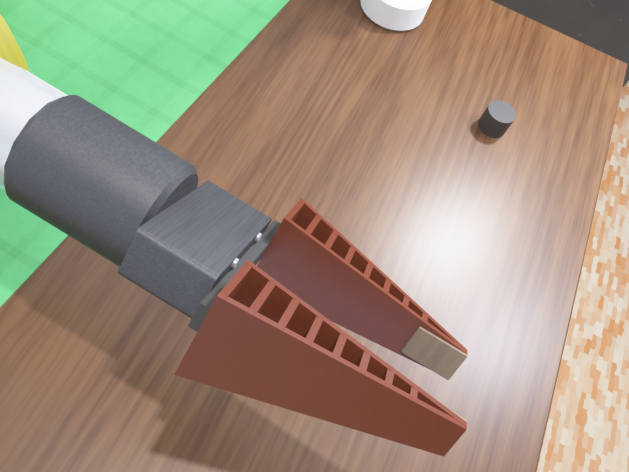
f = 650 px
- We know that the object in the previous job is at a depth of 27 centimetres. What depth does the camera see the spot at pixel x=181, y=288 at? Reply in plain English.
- Close to 26.7 centimetres.
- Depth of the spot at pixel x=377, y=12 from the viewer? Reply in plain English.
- The camera is 65.7 centimetres from the spot at pixel x=377, y=12.
